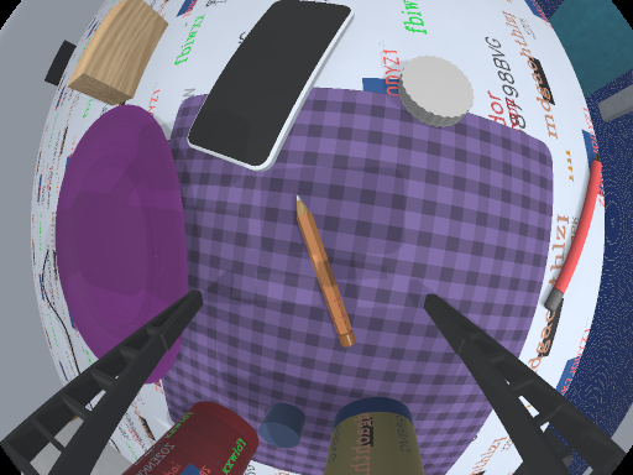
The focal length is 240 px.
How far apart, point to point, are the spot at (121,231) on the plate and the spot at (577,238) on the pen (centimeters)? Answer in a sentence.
The Euclidean distance from the spot at (121,231) on the plate to the spot at (577,238) on the pen measures 35.6 centimetres.
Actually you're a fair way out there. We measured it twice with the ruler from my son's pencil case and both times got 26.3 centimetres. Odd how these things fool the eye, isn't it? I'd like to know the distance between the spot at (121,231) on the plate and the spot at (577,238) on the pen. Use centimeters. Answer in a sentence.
Going straight from the spot at (121,231) on the plate to the spot at (577,238) on the pen covers 26.3 centimetres.
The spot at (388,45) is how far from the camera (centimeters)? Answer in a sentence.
Seen from the camera, the spot at (388,45) lies at a depth of 8.6 centimetres.
